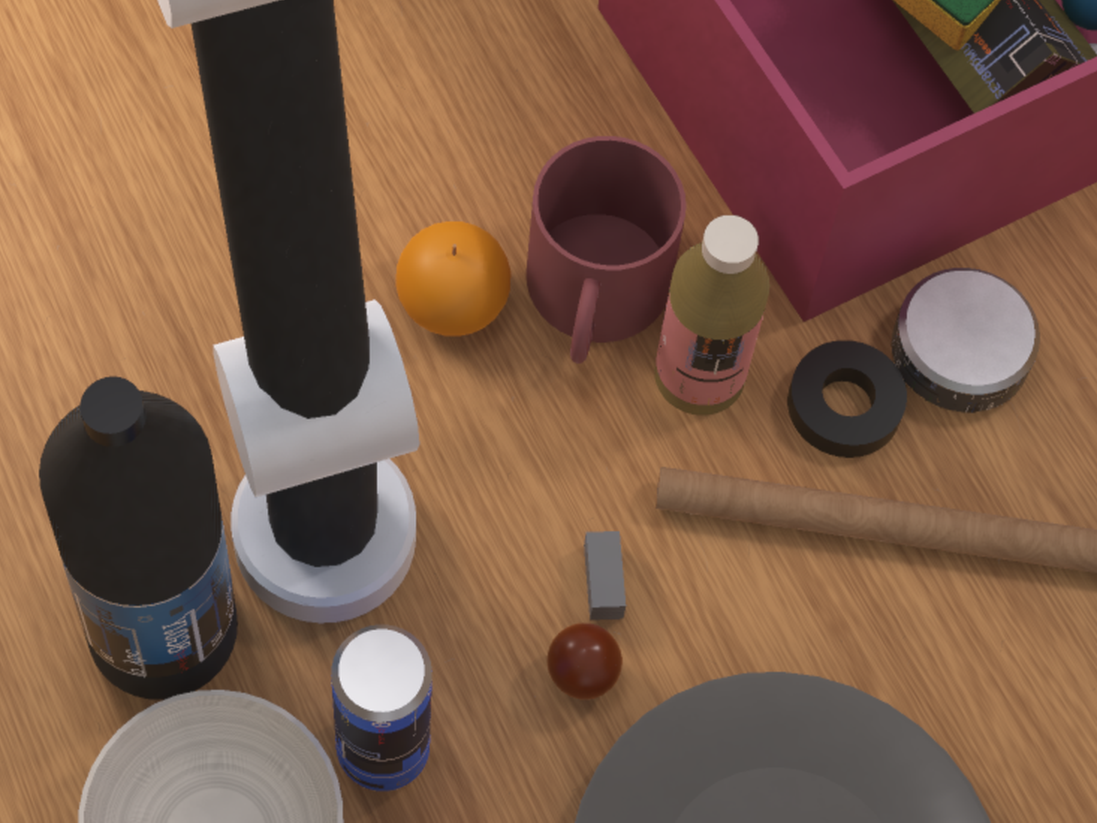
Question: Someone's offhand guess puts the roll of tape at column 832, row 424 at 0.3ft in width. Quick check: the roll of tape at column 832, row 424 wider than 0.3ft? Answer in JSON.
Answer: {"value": false}

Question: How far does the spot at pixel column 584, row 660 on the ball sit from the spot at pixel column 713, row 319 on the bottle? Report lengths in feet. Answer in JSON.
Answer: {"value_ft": 0.7}

